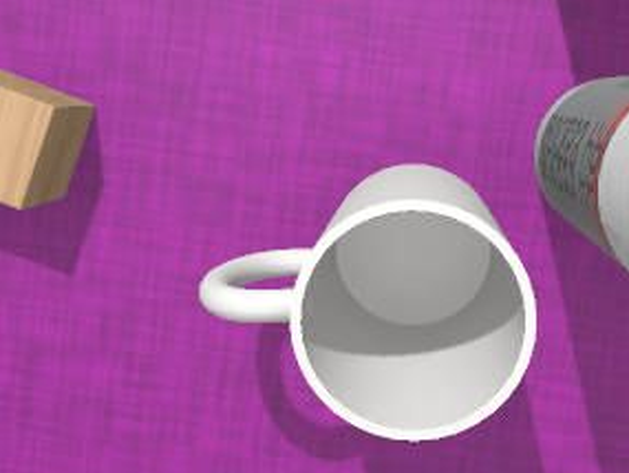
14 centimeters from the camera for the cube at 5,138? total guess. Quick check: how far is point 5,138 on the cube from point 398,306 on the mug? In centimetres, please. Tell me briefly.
Estimated: 16.1 centimeters.

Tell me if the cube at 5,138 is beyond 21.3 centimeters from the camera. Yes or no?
yes

